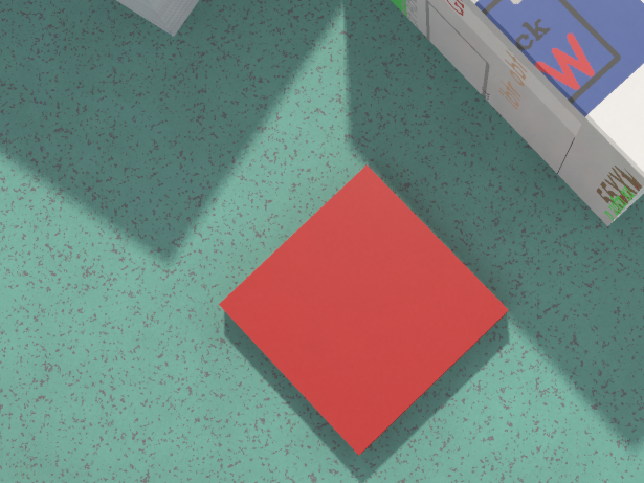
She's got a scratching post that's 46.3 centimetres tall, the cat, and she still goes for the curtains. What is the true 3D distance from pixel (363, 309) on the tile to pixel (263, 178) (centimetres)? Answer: approximately 5.2 centimetres
